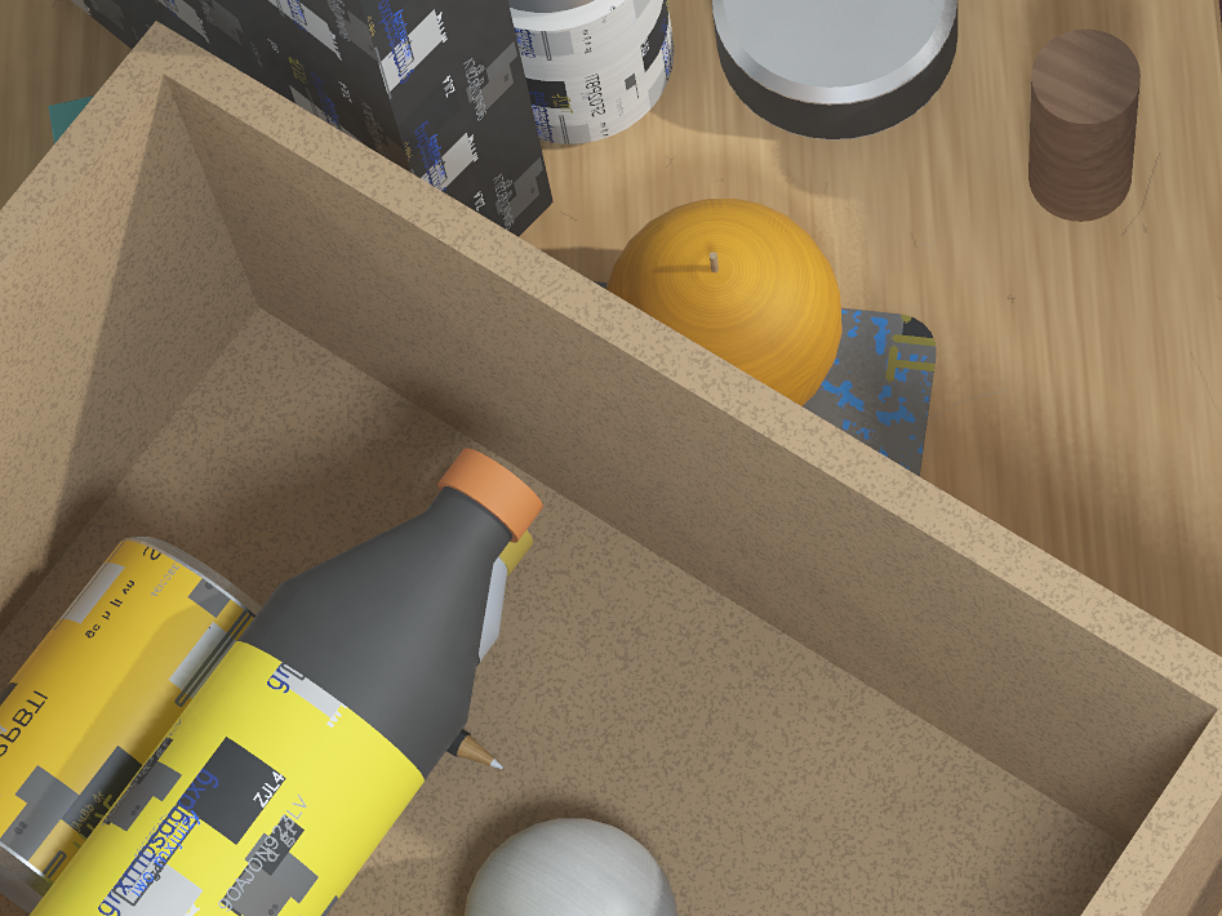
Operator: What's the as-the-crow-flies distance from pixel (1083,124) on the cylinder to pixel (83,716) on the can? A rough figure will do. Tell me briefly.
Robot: Close to 38 centimetres.
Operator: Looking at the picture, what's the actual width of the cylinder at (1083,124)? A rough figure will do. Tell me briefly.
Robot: Something like 3 centimetres.
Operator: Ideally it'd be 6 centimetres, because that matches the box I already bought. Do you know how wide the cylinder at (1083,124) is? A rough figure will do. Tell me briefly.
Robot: About 3 centimetres.
